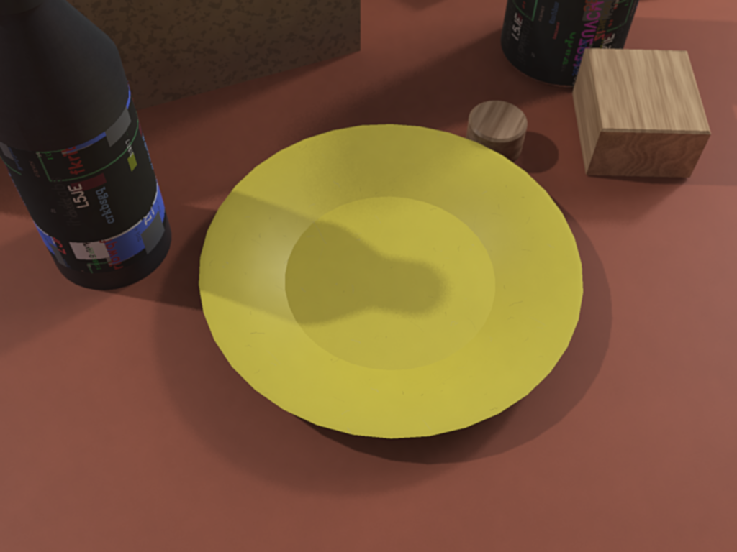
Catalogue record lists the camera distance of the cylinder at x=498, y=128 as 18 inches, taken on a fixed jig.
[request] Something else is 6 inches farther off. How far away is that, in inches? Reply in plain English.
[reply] That would be 24 inches.
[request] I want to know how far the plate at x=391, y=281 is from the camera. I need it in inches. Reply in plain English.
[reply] Measured from the camera, the plate at x=391, y=281 is 16.6 inches away.
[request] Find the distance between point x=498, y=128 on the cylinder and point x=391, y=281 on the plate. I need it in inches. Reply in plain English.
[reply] As the crow flies, point x=498, y=128 on the cylinder to point x=391, y=281 on the plate is 4.3 inches.
